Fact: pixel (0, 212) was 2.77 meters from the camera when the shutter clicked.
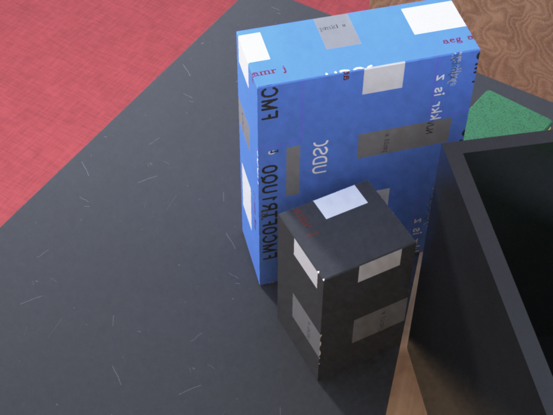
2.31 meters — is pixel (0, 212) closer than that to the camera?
nope
